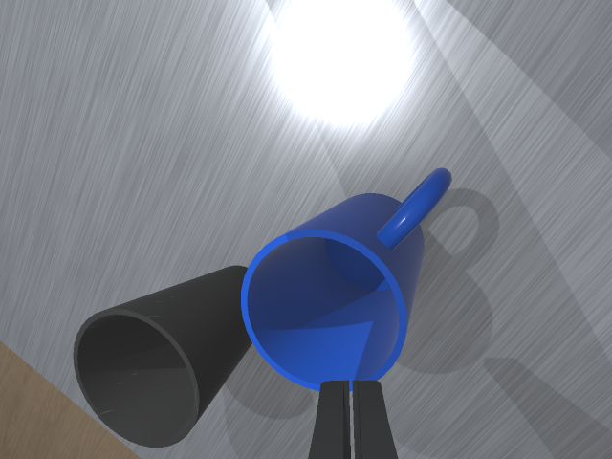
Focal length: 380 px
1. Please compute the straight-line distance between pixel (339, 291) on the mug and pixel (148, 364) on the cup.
0.131 metres
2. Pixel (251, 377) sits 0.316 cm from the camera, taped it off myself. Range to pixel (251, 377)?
About 0.316 metres, going by the photo. Is 0.316 cm a typo?
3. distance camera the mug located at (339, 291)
0.248 metres
